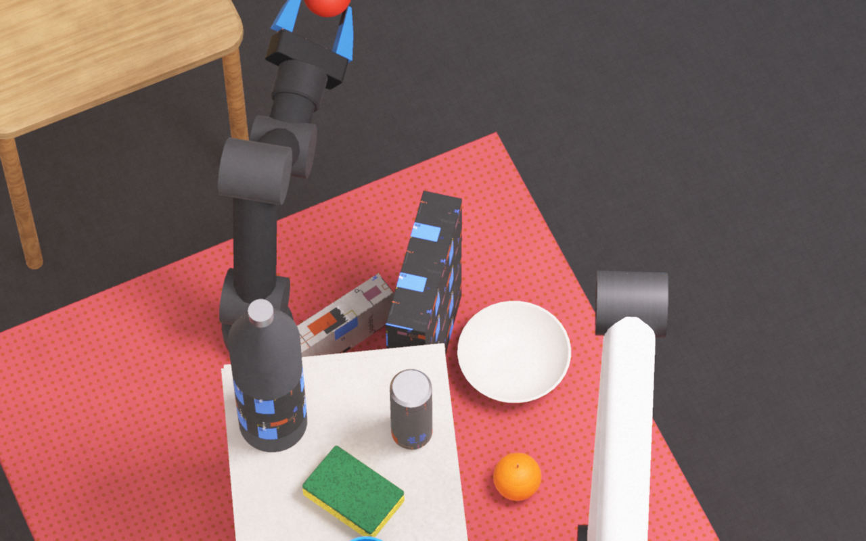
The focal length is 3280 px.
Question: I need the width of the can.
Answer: 0.05 m

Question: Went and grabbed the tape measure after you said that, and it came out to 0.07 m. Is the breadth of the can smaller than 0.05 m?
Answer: no

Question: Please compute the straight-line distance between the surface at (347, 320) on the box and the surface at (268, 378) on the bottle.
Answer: 0.71 m

